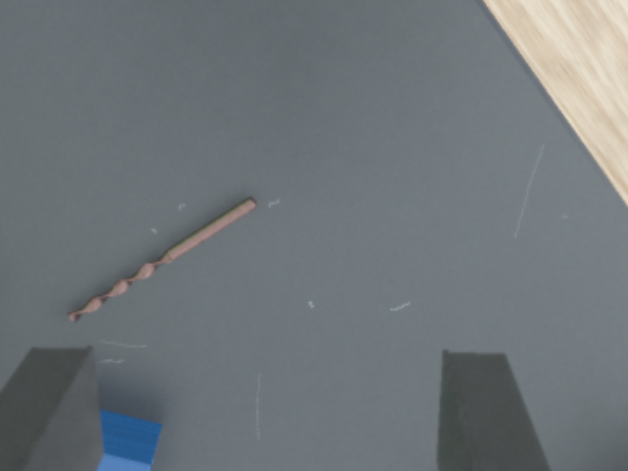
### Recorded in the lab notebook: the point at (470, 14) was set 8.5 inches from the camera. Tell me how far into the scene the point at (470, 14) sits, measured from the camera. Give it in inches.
8.5 inches

